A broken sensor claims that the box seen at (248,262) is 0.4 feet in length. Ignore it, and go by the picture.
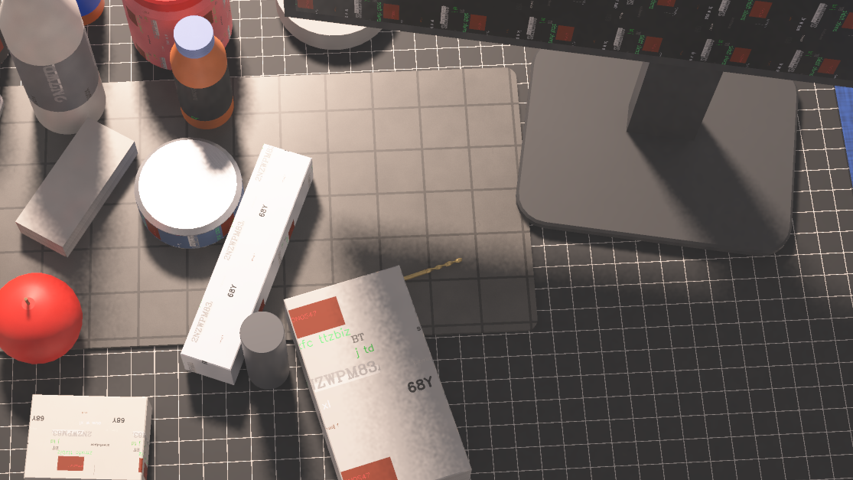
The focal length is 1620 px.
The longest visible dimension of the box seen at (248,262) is 0.6 feet.
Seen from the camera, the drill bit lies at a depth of 4.2 feet.
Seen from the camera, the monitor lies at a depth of 4.3 feet.
